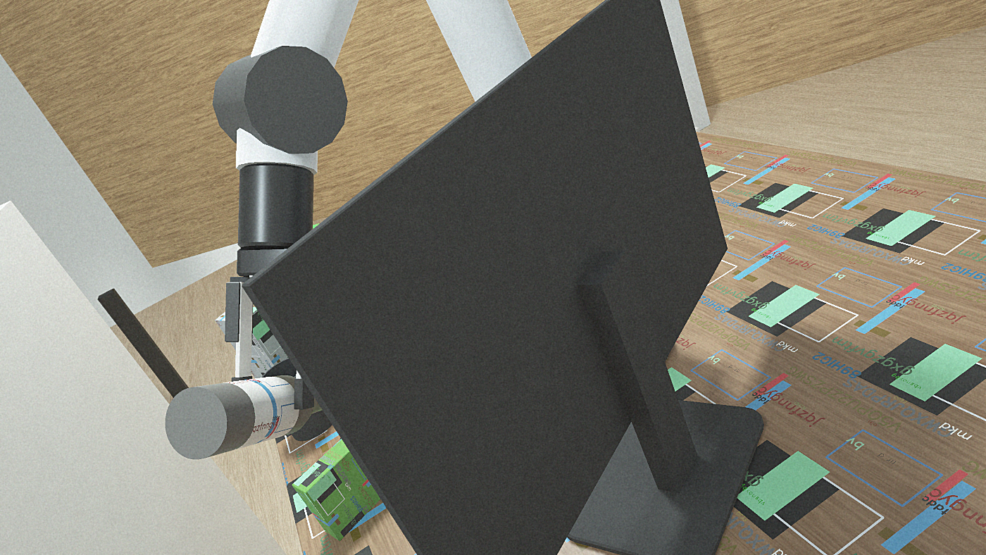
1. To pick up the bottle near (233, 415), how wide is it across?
57 millimeters
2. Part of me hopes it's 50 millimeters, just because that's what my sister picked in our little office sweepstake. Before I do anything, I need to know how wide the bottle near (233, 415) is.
57 millimeters
